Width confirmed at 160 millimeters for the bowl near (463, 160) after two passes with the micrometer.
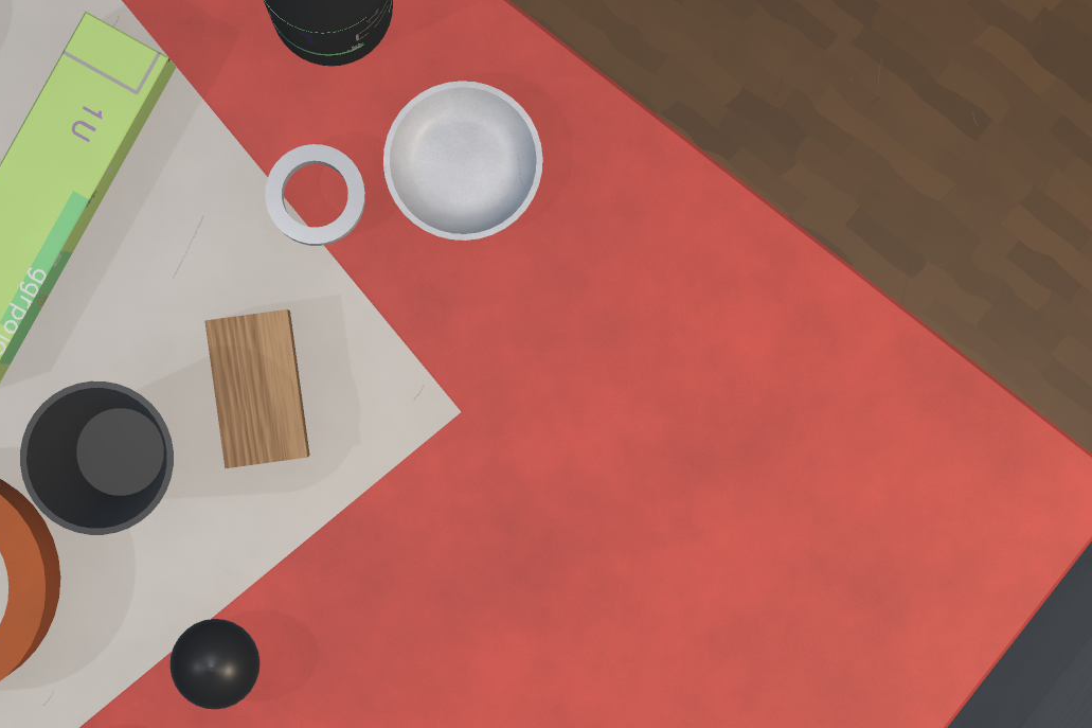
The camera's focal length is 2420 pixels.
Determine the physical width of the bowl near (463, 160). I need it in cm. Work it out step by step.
Physical span = 16.0 cm (as stated)
There's nothing to calculate: the width is 16.0 cm.
